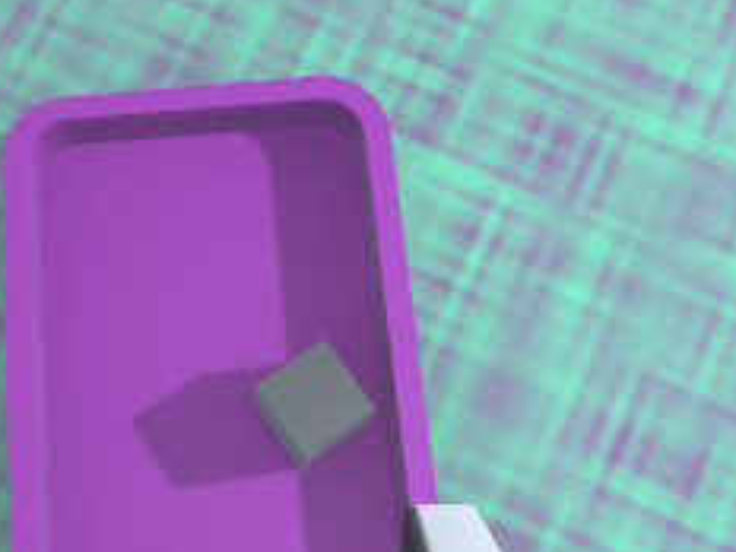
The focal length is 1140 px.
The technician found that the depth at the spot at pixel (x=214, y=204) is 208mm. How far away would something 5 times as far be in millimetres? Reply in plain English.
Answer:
That comes to 1040mm.
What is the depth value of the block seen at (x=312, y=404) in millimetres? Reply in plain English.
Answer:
Depth: 185mm.
